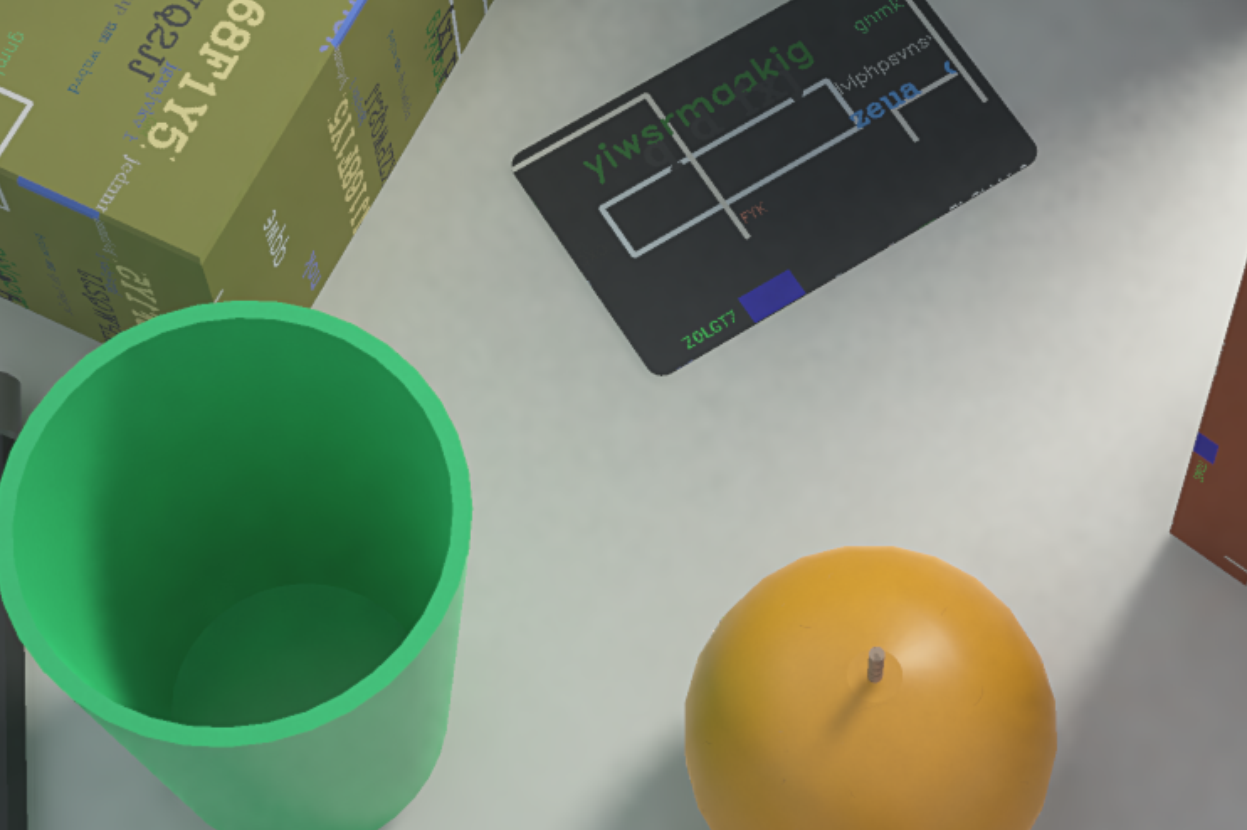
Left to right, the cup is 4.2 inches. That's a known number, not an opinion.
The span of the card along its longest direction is 4.1 inches.
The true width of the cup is 4.2 inches.
